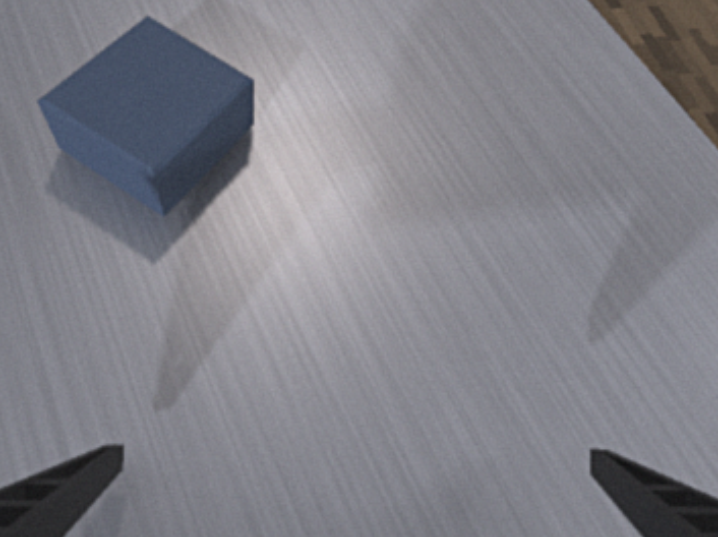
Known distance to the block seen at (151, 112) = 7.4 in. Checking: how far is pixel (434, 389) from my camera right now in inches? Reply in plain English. Relative to the camera, pixel (434, 389) sits at a depth of 7.6 in.
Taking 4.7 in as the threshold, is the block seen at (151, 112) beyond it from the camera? yes
